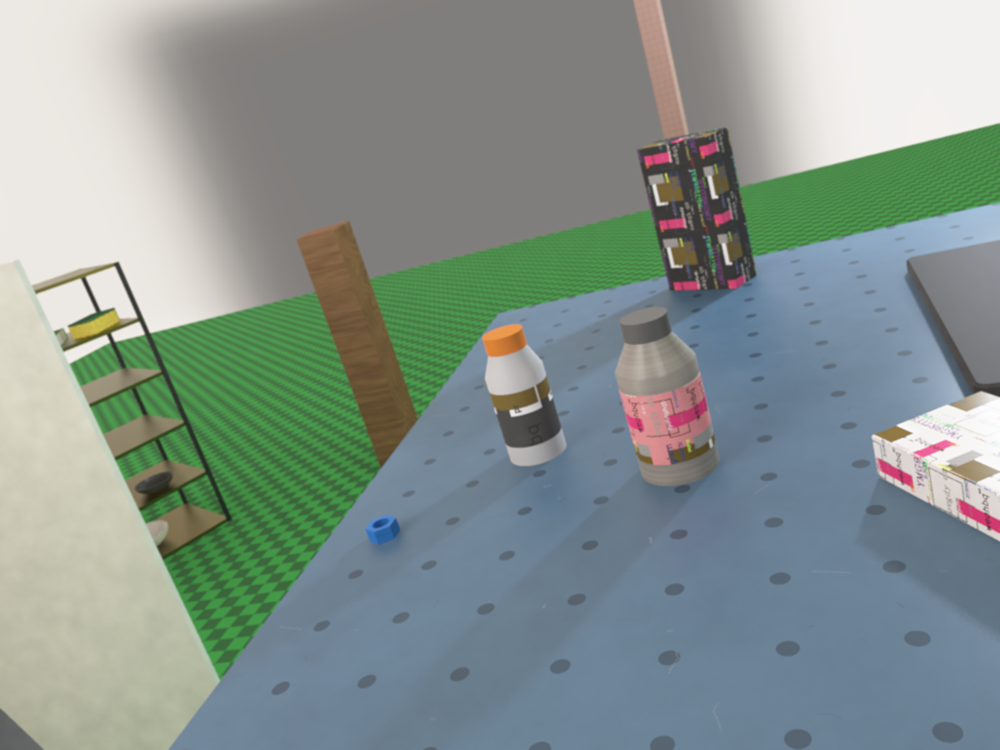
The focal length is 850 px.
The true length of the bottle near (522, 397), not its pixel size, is 10.3 cm.
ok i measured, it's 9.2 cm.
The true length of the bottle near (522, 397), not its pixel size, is 9.2 cm.
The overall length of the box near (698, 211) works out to 14.5 cm.
